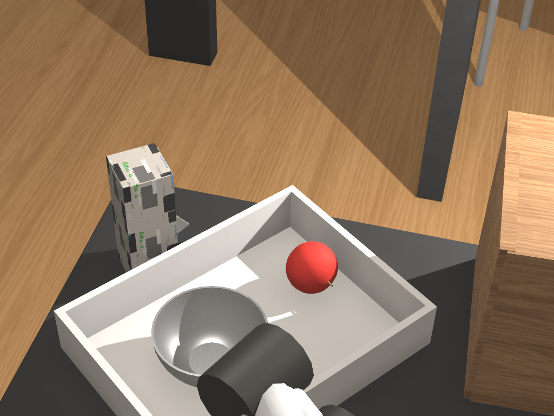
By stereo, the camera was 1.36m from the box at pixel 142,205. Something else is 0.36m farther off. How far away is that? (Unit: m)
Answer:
1.72
